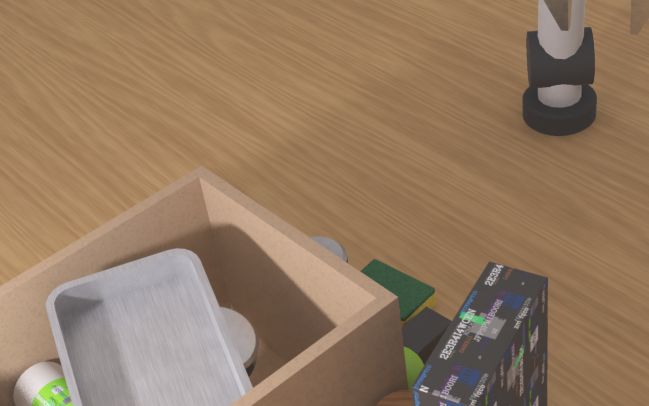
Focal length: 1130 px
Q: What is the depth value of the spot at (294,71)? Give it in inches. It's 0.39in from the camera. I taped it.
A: 0.39in can't be right. It looks like about 68.1in.
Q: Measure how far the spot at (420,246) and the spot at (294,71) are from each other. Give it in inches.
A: 17.9in.
